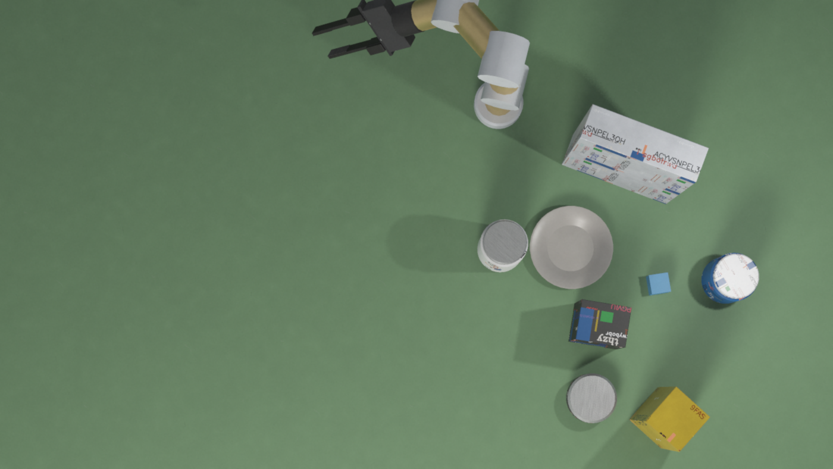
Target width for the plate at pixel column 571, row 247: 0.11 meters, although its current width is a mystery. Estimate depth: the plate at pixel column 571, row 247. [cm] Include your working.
Real span ≈ 14.3 cm
Edges: (530, 247), (612, 247)
Span in pixels = 612 − 530 = 82 px
Focal length ≈ 1580 px
Depth = focal length × real span / span in pixels = 1580 × 14.3 / 82 = 275.5 cm
